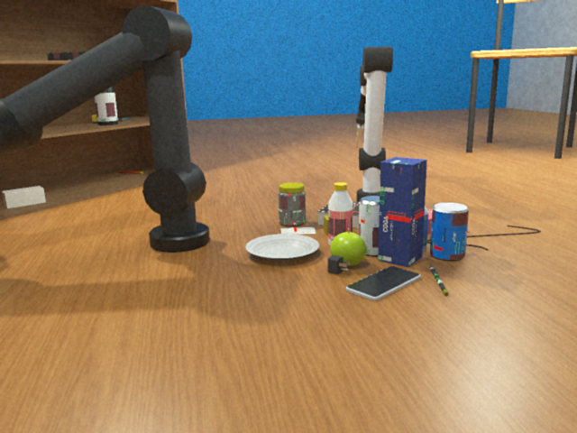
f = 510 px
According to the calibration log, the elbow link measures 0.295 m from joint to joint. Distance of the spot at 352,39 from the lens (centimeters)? 460
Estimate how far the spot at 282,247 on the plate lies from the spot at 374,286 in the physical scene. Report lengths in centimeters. 29.5
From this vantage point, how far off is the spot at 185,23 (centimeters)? 112.7
